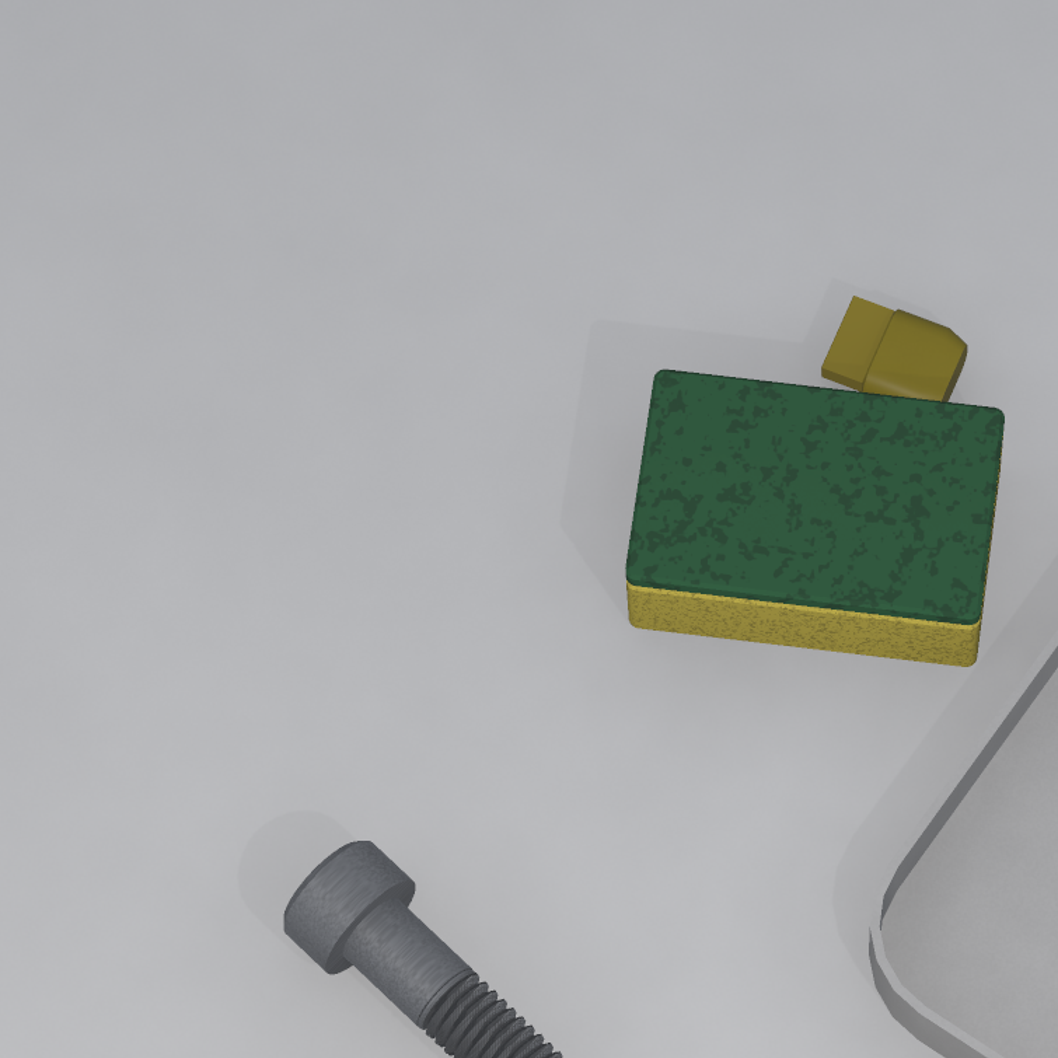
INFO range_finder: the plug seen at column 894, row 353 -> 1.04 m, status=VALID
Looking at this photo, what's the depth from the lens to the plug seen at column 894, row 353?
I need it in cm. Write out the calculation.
Depth ≈ 104.0 cm (given)
So the depth is 104.0 cm.
